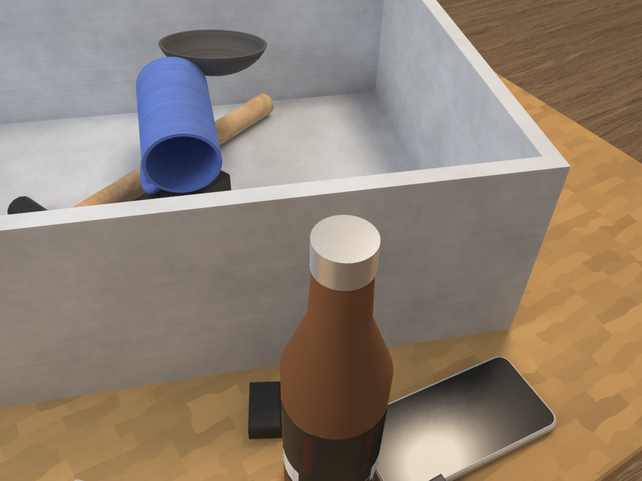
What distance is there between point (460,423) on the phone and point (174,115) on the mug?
Approx. 12.8 inches.
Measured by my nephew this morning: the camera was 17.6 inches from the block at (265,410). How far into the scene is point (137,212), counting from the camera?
Approx. 14.4 inches.
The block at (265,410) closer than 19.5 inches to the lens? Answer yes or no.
Yes.
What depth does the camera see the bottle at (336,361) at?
Approx. 11.6 inches.
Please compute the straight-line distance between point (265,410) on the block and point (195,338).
Approx. 2.8 inches.
